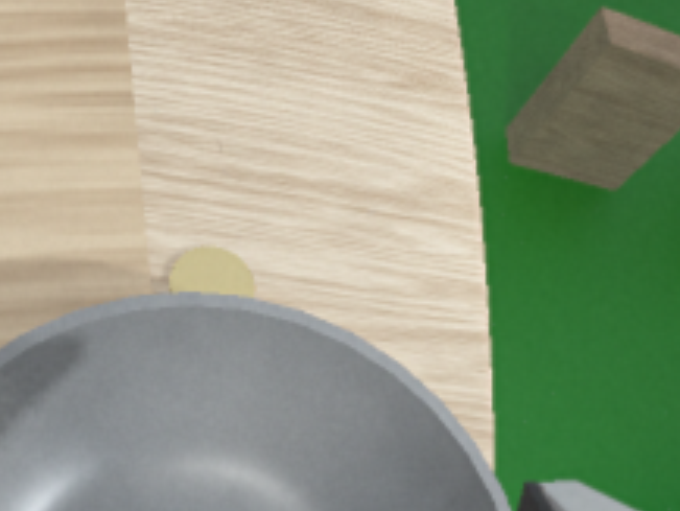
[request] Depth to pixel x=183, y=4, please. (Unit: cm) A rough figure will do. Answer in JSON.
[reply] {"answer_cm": 24}
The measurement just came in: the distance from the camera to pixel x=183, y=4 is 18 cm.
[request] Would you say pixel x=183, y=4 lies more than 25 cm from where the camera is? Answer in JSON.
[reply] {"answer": false}
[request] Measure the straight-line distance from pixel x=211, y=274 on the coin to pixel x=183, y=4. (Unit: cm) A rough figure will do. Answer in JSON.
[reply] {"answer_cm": 7}
